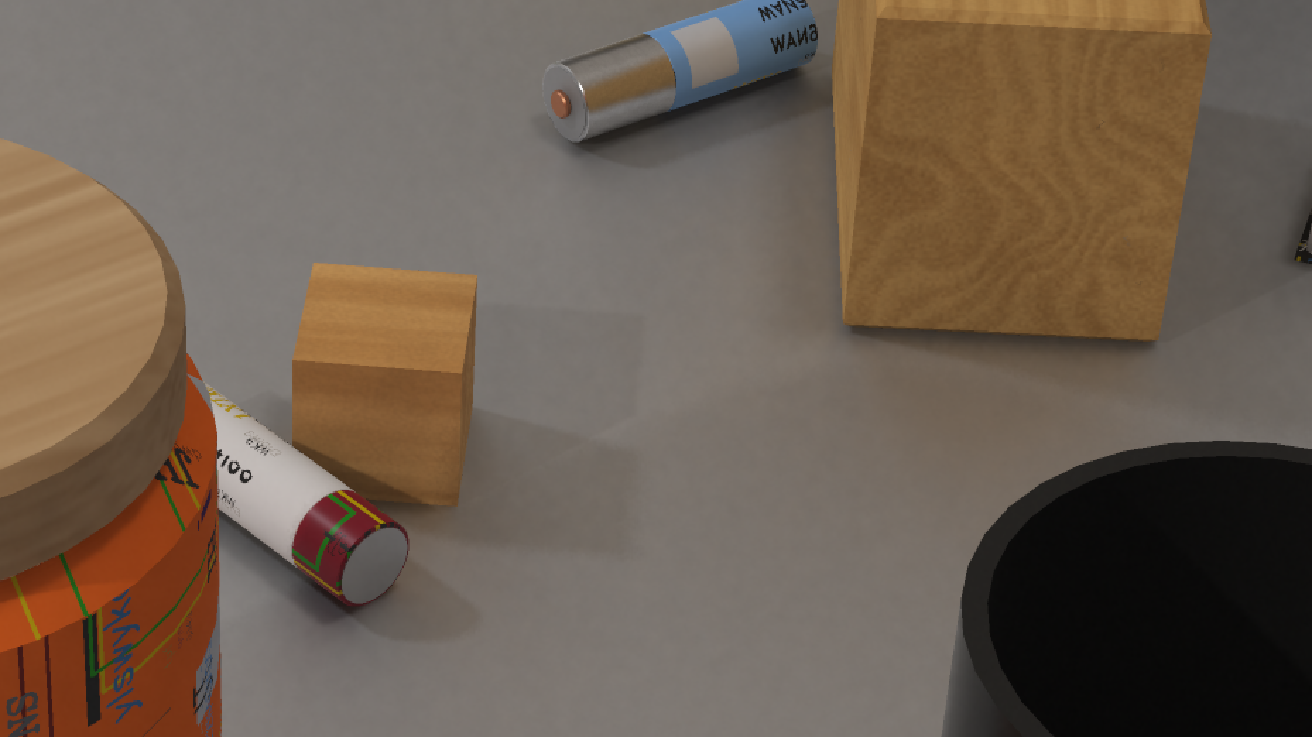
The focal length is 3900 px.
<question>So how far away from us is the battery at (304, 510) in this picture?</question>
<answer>approximately 578 mm</answer>
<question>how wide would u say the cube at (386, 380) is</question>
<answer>approximately 27 mm</answer>
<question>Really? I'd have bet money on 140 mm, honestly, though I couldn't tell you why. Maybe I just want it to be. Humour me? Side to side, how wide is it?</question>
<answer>approximately 27 mm</answer>
